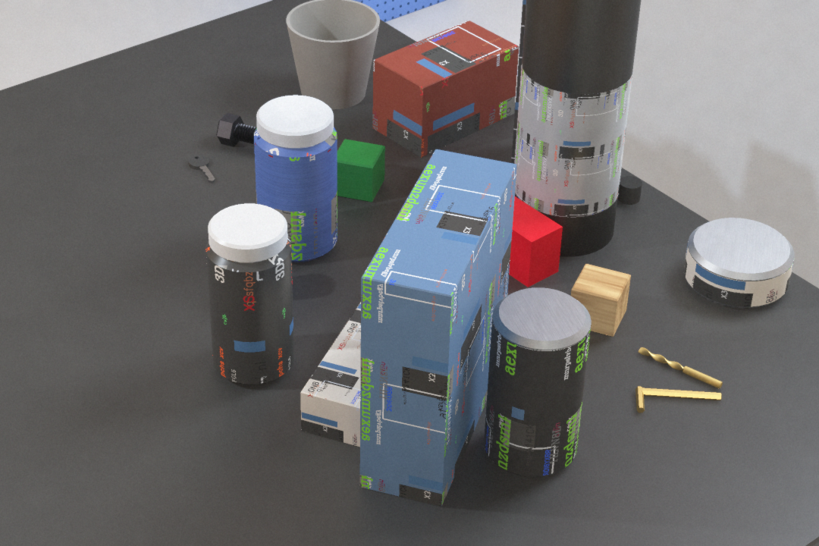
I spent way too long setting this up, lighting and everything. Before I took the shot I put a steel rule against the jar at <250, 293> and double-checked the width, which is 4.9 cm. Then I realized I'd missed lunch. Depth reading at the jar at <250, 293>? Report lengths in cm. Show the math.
Real size ≈ 4.9 cm (as stated)
Edges: (209, 296), (292, 291)
Size in the image = √((292 - 209)² + (296 - 291)²) = 83 px
Focal length ≈ 1630 px
Distance = focal length · real size / size in the image = 1630 · 4.9 / 83 = 96.2 cm
